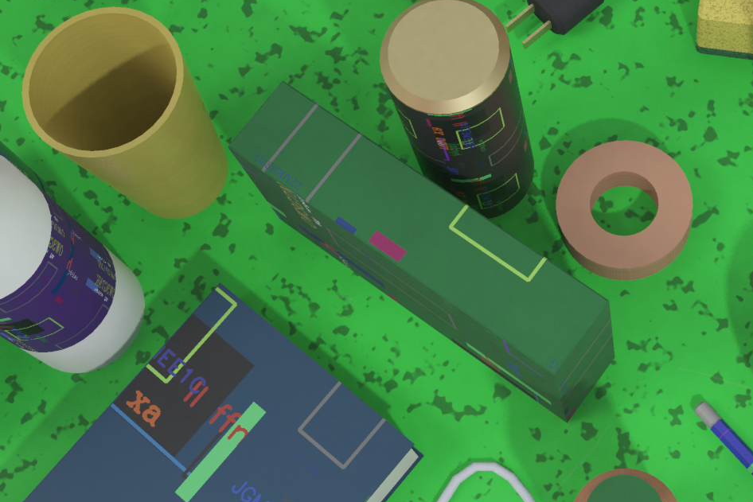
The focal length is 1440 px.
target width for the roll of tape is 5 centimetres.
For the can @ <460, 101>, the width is 5 centimetres.
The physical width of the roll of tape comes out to 6 centimetres.
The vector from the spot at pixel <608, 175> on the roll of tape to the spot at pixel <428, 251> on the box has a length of 12 centimetres.
